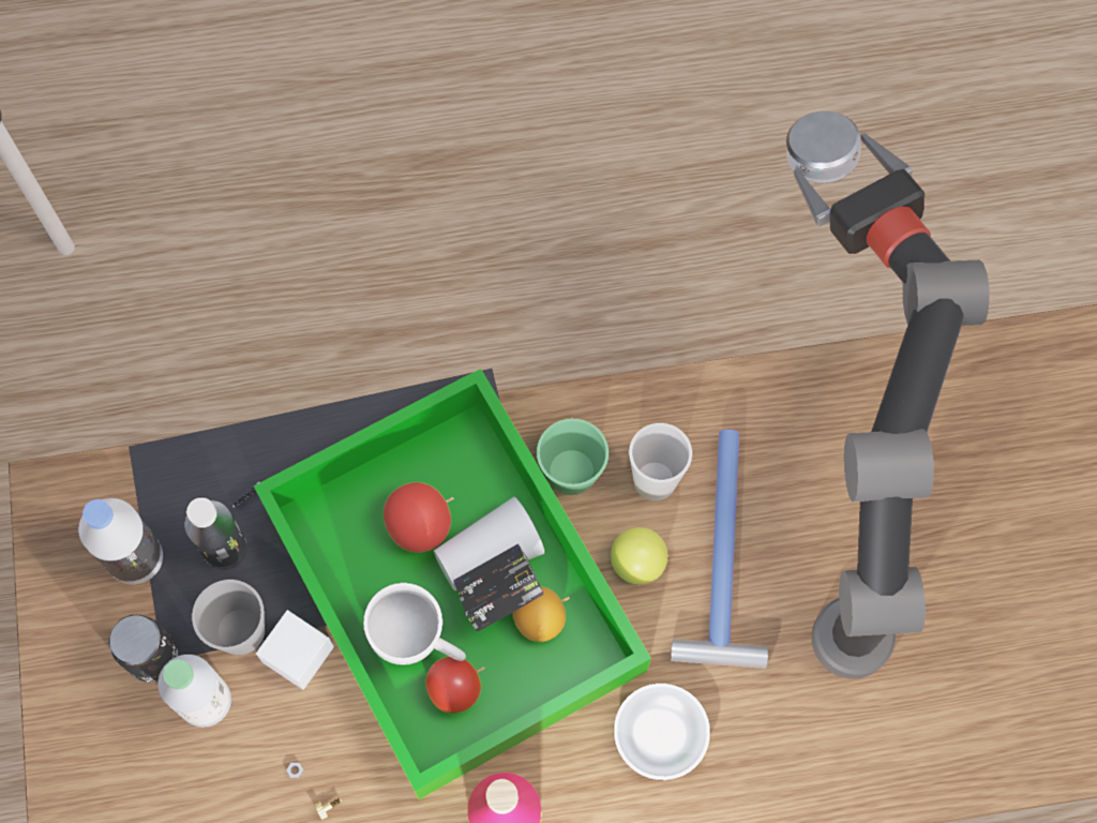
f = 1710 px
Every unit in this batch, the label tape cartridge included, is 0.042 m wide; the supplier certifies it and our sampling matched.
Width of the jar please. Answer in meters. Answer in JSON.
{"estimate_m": 0.07}

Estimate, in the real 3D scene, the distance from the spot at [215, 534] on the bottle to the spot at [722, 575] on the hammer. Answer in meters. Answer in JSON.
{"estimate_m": 0.59}

